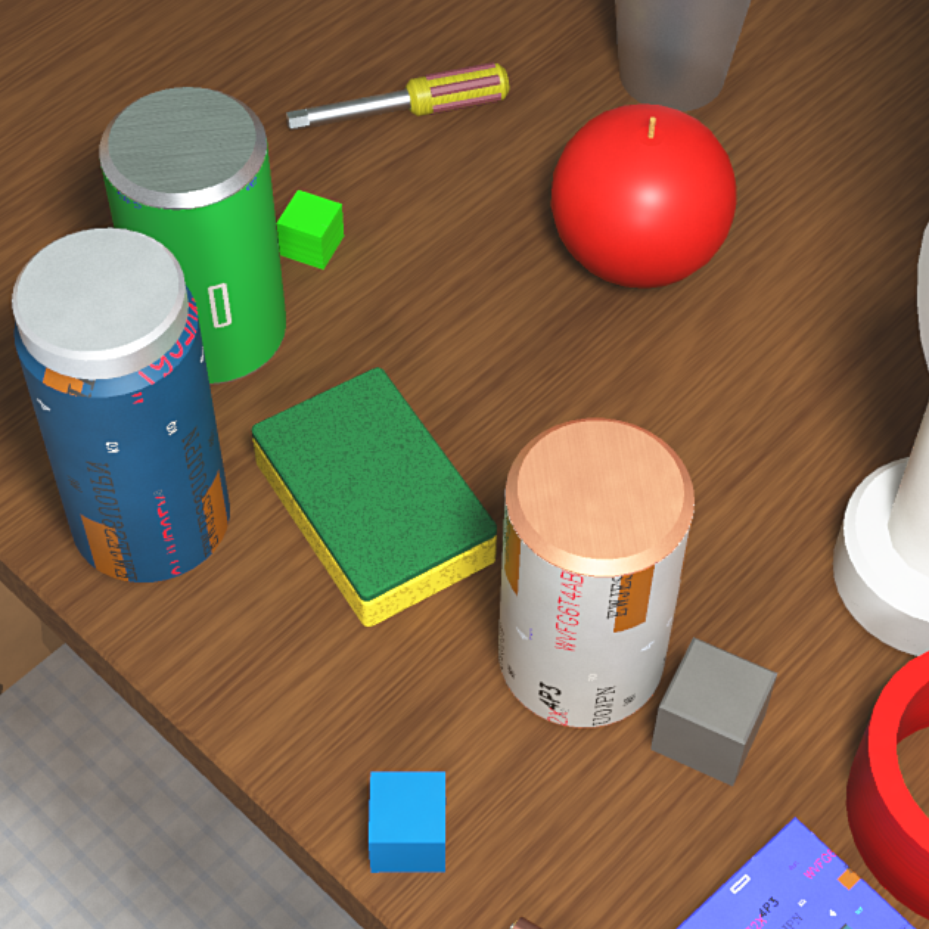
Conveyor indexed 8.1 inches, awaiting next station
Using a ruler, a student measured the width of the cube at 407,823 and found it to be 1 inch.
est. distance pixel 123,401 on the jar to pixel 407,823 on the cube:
7 inches.
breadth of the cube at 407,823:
1 inch.
